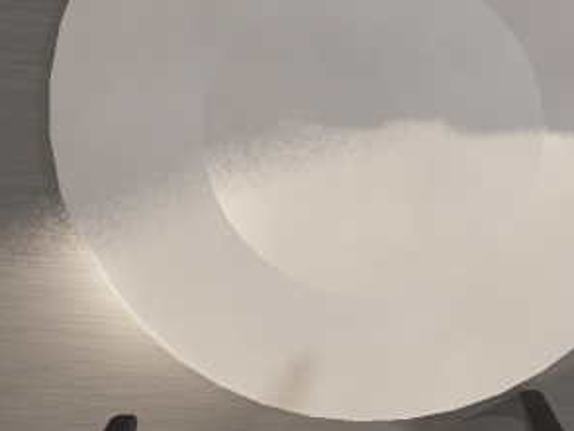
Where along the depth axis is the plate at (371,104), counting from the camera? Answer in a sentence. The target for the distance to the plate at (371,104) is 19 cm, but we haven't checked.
The depth of the plate at (371,104) is 22.9 cm.
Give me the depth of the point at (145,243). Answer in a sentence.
The camera depth at the point at (145,243) is 24.6 cm.
